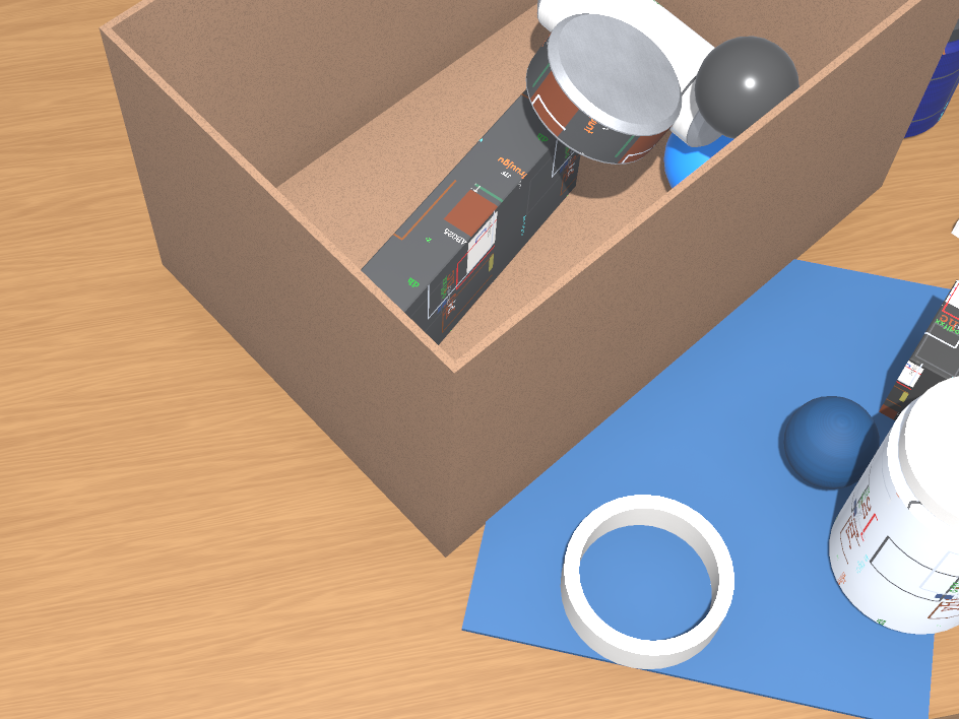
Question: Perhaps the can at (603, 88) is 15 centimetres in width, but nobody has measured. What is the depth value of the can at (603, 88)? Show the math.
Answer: True span ≈ 8.2 cm
Edges: (544, 41), (662, 135)
Span in pixels = √((662 − 544)² + (135 − 41)²) = 151 px
Focal length ≈ 1550 px
Distance from the camera = focal length × true span / span in pixels = 1550 × 8.2 / 151 = 84.2 cm
